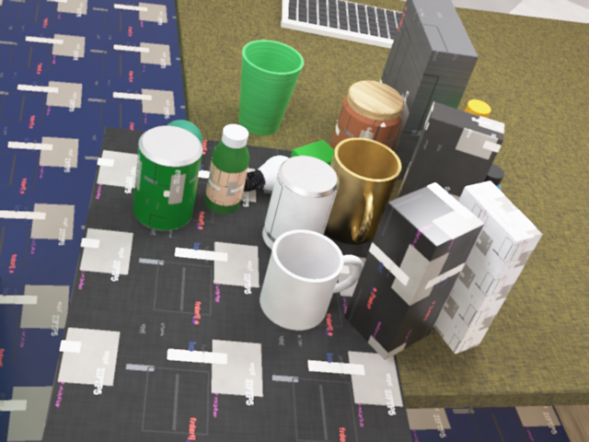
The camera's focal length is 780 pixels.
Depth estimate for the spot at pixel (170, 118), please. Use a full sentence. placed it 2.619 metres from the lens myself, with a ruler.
Seen from the camera, the spot at pixel (170, 118) lies at a depth of 2.619 metres.

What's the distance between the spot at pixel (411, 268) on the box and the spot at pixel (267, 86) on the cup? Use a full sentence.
The distance from the spot at pixel (411, 268) on the box to the spot at pixel (267, 86) on the cup is 0.398 metres.

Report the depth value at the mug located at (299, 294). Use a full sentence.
The z-distance from the camera to the mug located at (299, 294) is 0.845 metres.

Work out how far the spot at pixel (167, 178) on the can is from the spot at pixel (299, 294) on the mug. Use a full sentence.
The straight-line distance between the spot at pixel (167, 178) on the can and the spot at pixel (299, 294) on the mug is 0.205 metres.

